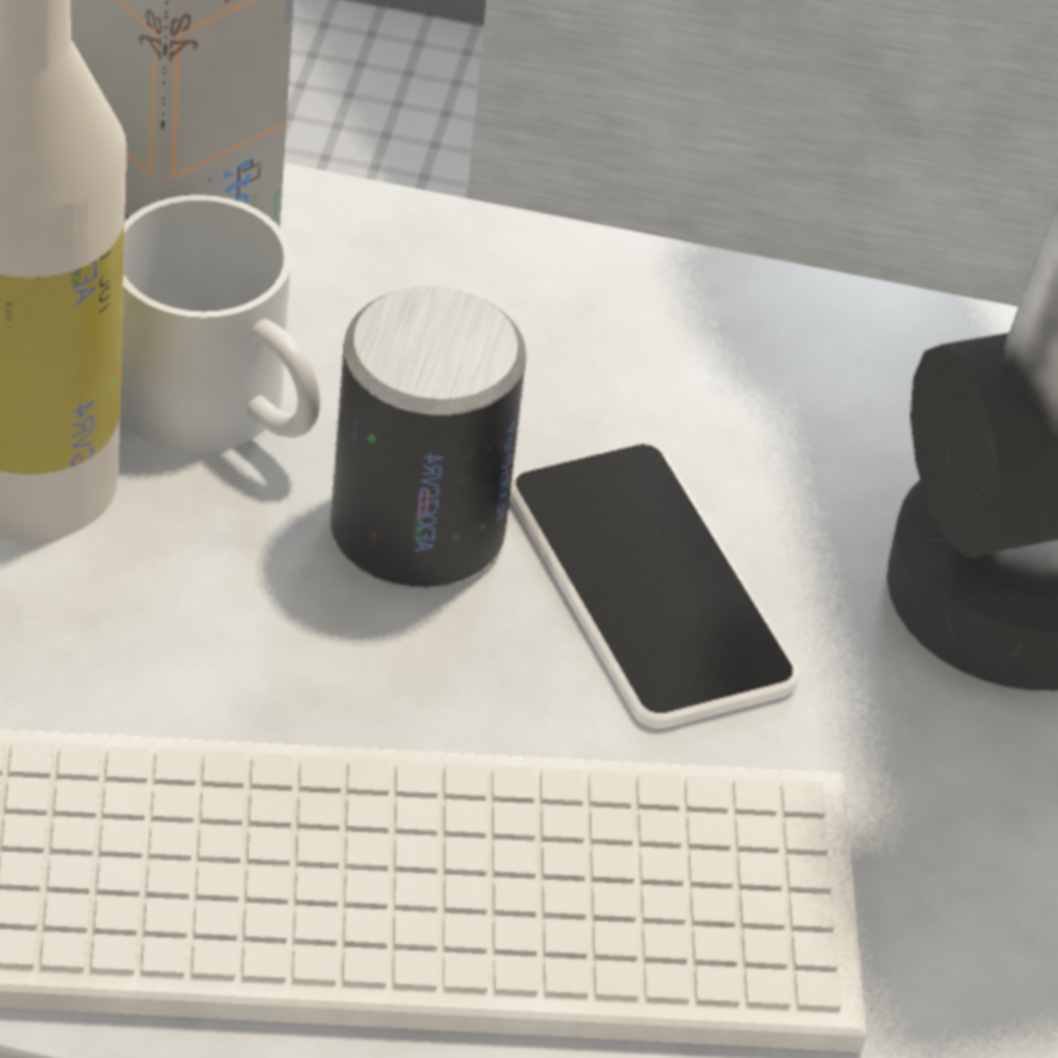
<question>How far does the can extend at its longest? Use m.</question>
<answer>0.13</answer>
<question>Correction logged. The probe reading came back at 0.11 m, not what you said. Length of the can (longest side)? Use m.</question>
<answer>0.11</answer>
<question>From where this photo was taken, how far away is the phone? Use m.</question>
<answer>1.53</answer>
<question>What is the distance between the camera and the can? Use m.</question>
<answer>1.48</answer>
